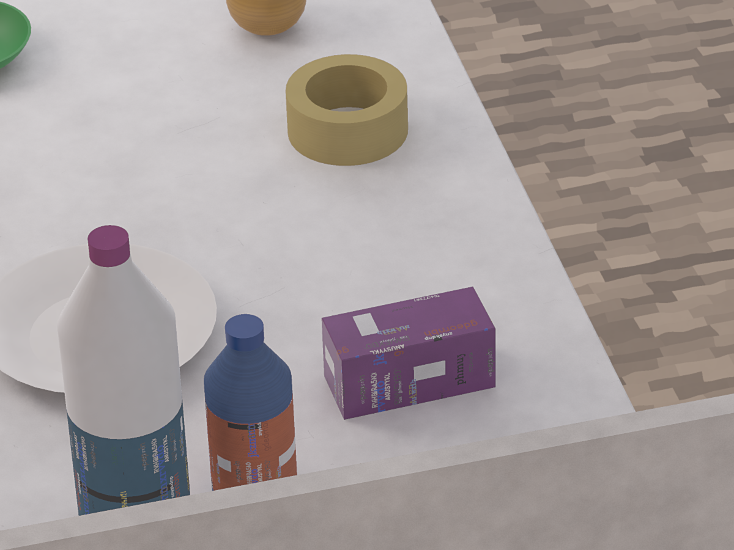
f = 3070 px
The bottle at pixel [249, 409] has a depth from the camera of 2.38 meters.
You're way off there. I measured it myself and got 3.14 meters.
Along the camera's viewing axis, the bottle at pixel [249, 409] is 3.14 meters out.
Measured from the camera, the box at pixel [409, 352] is 3.33 meters away.
